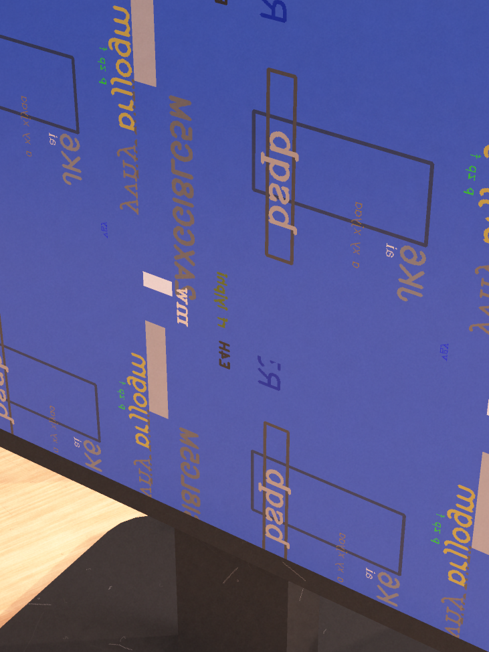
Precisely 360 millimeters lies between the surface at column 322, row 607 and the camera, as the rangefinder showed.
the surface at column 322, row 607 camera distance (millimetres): 360
